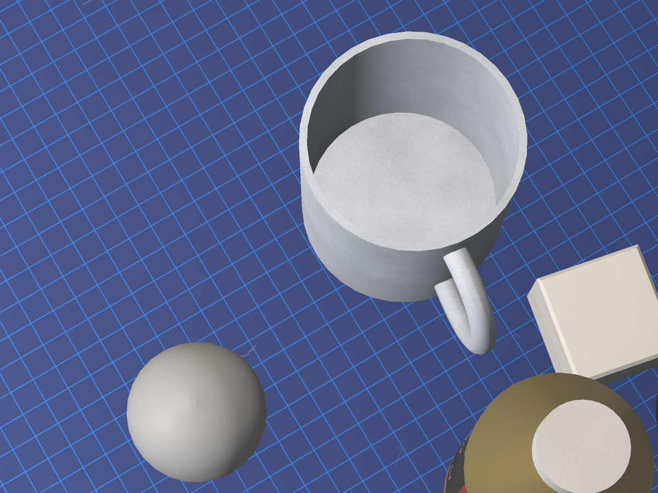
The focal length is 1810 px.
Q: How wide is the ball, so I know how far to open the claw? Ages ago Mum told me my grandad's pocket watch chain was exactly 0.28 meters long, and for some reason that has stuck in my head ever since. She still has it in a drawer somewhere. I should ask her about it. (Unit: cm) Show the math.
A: Distance: about 72.3 cm
Edge pixels: (127, 423), (265, 400)
Size in the image = sqrt((265 - 127)^2 + (423 - 400)^2) = 140 px
True size = distance * size in the image / focal length = 72.3 * 140 / 1810 = 5.6 cm
